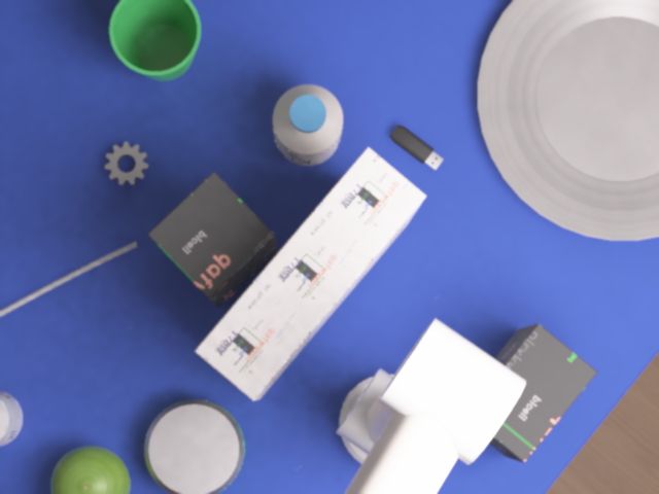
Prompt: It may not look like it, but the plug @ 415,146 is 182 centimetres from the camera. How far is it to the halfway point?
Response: 91 centimetres

